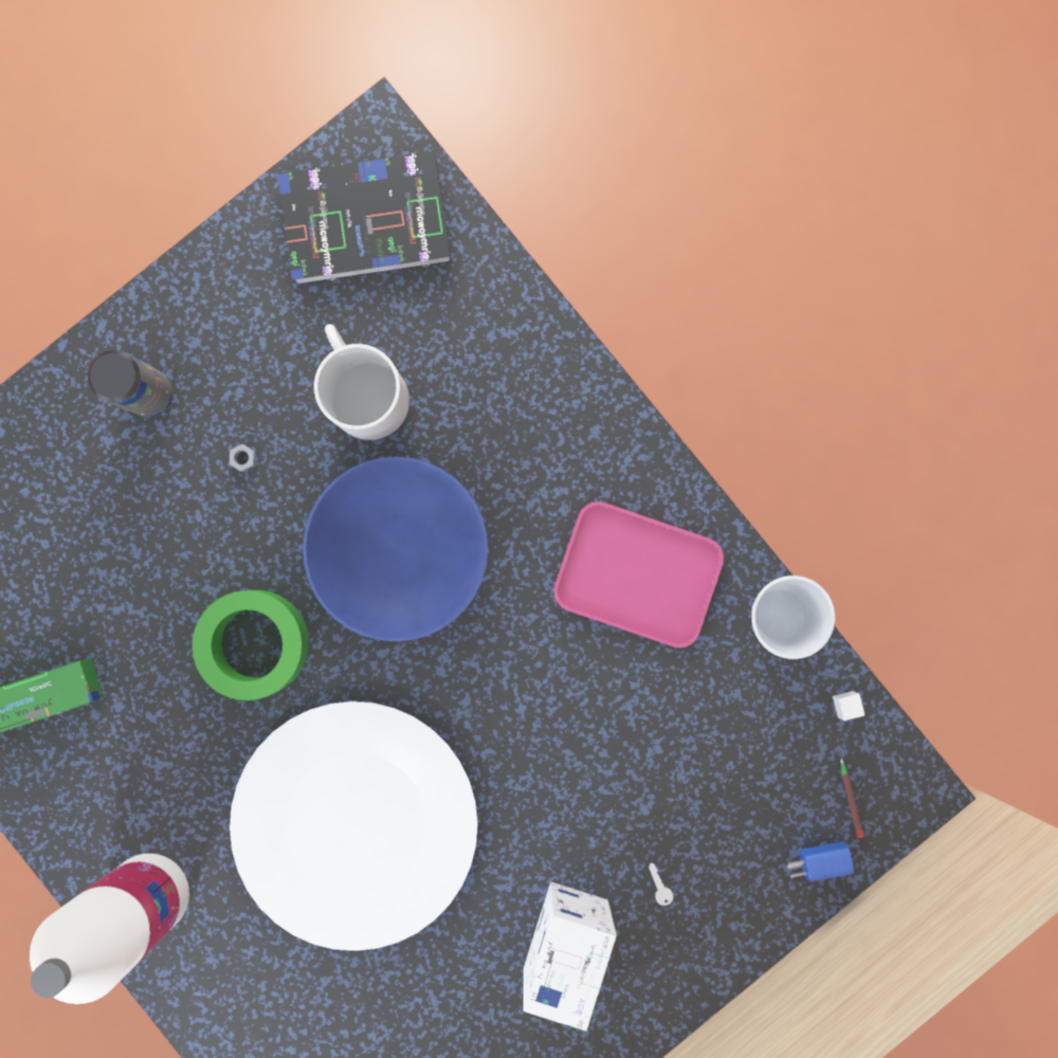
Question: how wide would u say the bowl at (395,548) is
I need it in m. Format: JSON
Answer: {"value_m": 0.19}

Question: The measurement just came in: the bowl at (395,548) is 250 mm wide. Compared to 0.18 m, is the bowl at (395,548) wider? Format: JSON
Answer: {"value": true}

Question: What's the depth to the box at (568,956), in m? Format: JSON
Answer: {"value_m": 1.71}

